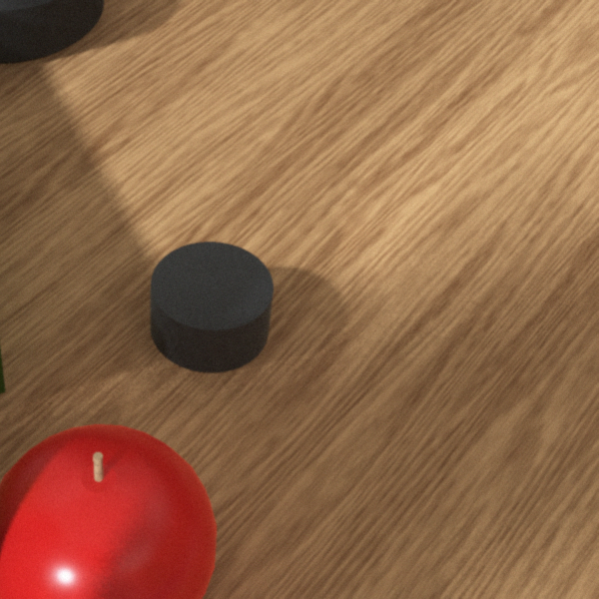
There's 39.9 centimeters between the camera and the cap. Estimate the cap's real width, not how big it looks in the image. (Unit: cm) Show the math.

Distance from the camera = 39.9 cm, as given
Edge pixels: (151, 305), (271, 309)
Apparent span = √((271 - 151)² + (309 - 305)²) = 120 px
Focal length ≈ 1300 px
Physical span = distance from the camera × apparent span / focal length = 39.9 × 120 / 1300 = 3.7 cm
